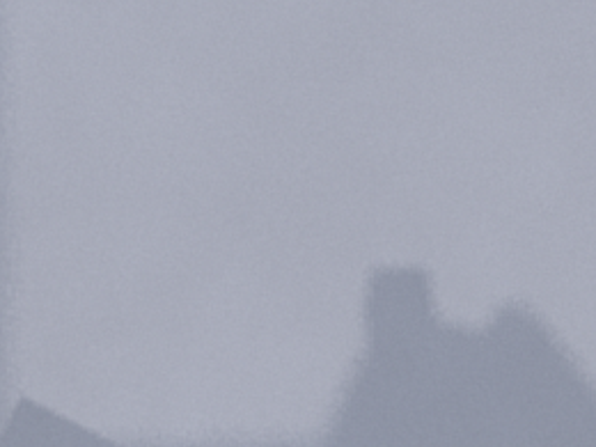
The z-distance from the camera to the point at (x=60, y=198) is 23.2 centimetres.
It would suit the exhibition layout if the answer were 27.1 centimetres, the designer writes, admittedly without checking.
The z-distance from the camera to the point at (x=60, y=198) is 23.2 centimetres.
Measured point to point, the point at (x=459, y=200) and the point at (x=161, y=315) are 5 centimetres apart.
